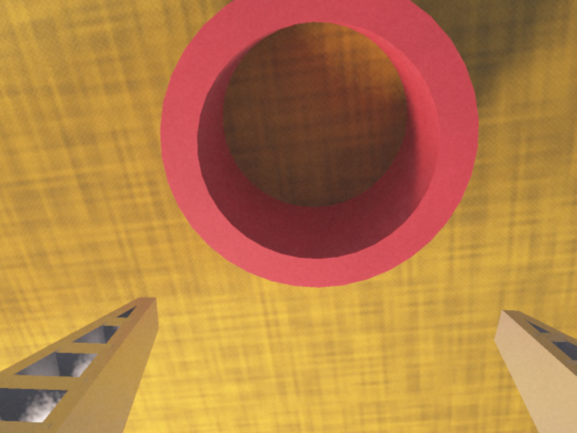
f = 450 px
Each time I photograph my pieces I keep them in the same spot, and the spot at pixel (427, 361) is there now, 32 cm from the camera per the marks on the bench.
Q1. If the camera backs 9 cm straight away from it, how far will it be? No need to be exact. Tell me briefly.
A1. It works out to 41 cm.

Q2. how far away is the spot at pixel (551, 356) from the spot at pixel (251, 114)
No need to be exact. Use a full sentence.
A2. A straight line from the spot at pixel (251, 114) to the spot at pixel (551, 356) would be 19 cm long.

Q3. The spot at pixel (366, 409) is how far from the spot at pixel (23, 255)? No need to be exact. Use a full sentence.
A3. Going straight from the spot at pixel (23, 255) to the spot at pixel (366, 409) covers 27 cm.

